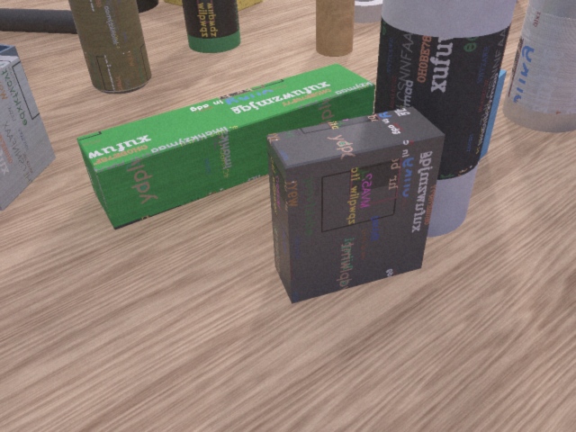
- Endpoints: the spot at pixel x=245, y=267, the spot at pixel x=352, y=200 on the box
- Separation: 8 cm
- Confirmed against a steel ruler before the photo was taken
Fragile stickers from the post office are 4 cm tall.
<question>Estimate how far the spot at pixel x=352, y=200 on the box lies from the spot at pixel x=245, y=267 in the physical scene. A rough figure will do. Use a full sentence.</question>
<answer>The Euclidean distance from the spot at pixel x=352, y=200 on the box to the spot at pixel x=245, y=267 measures 8 cm.</answer>
